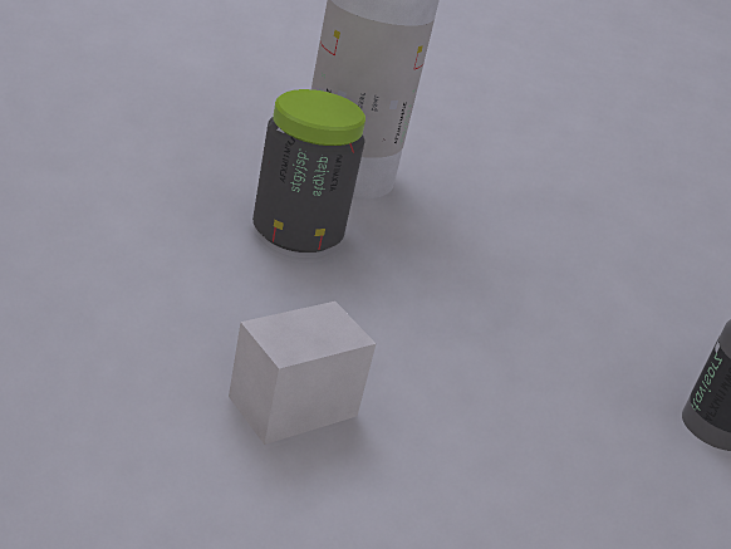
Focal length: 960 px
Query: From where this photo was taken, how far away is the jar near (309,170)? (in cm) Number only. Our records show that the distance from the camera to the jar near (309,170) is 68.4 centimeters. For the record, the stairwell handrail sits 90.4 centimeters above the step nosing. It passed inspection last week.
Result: 68.4
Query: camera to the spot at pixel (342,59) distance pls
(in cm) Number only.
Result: 75.8
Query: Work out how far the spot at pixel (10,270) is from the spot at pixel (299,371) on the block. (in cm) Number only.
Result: 23.4
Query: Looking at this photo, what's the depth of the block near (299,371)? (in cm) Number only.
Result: 52.8
